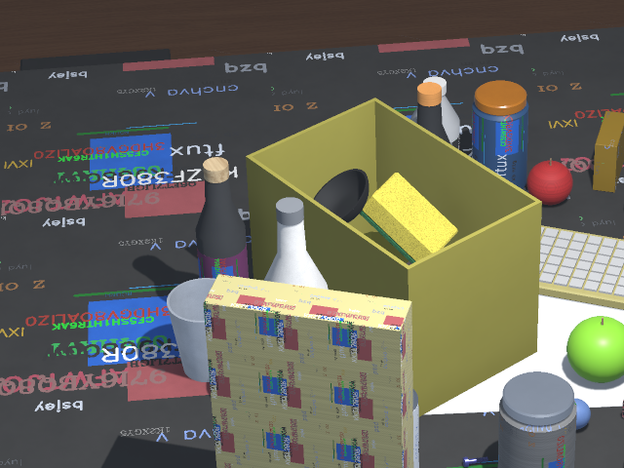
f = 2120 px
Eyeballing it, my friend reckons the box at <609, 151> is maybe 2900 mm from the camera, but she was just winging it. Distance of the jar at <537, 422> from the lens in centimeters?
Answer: about 228 centimetres
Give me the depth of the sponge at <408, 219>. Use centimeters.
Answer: about 250 centimetres
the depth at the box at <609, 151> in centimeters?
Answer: about 279 centimetres
